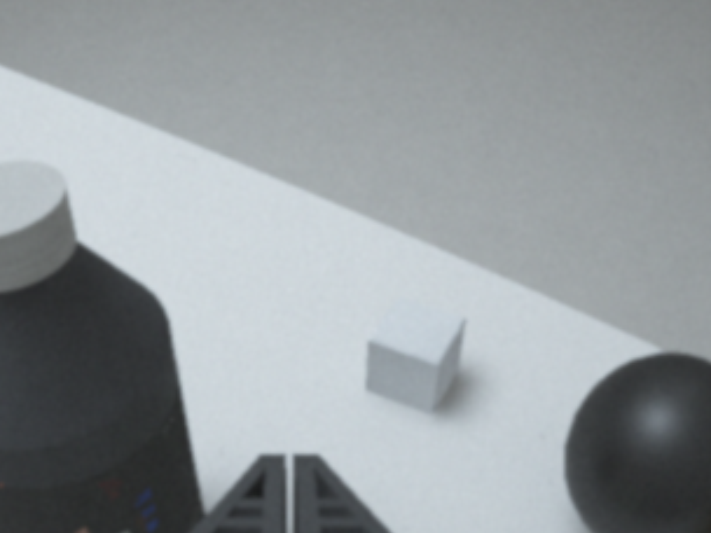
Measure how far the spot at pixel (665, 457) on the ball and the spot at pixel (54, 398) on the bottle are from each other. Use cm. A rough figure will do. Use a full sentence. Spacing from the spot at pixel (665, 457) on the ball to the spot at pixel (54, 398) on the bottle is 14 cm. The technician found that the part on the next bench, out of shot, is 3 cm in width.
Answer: Between the spot at pixel (665, 457) on the ball and the spot at pixel (54, 398) on the bottle, the distance is 14 cm.
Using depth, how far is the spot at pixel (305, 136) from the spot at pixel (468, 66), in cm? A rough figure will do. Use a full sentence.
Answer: From the spot at pixel (305, 136) to the spot at pixel (468, 66) it is 56 cm.
